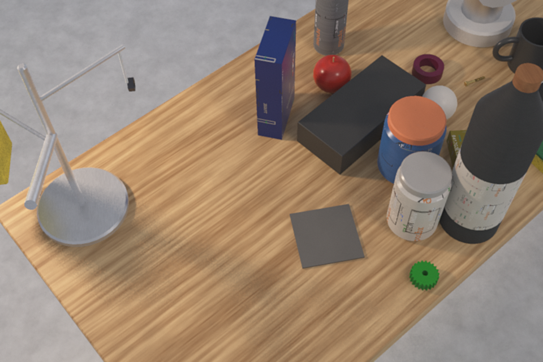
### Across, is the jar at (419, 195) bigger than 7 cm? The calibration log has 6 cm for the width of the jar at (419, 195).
no

